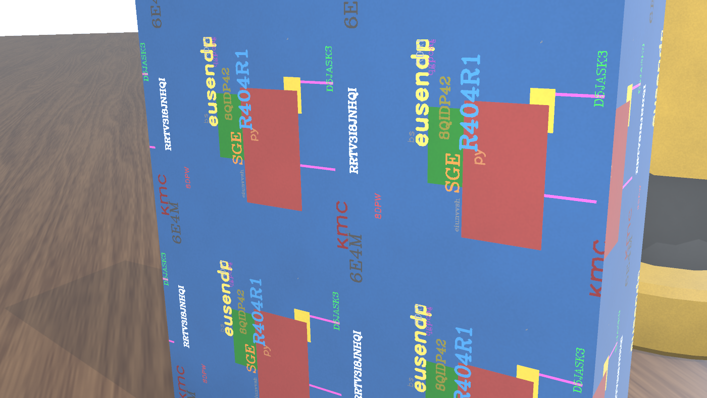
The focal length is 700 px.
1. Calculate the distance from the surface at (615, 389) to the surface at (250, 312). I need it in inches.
4.8 inches
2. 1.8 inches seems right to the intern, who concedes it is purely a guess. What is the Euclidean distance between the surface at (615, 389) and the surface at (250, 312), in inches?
Straight line: 4.8 inches.
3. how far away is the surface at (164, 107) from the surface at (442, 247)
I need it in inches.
Straight line: 4.4 inches.
